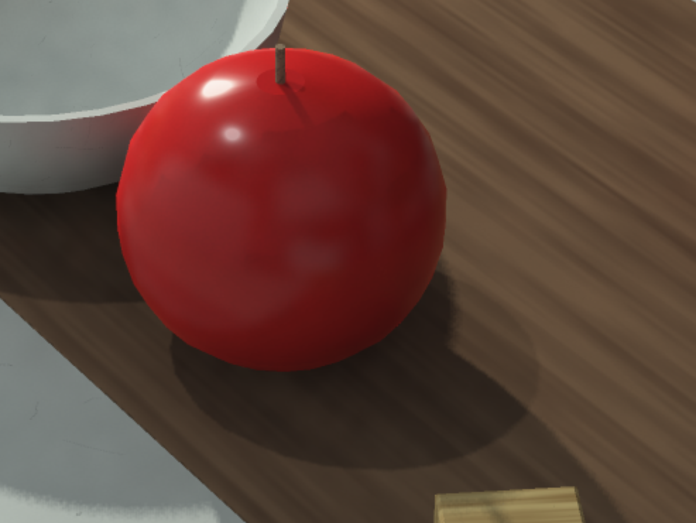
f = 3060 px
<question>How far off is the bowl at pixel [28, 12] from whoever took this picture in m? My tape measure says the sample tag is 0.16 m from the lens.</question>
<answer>0.91 m</answer>
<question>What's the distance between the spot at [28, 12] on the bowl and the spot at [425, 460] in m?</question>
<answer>0.22 m</answer>
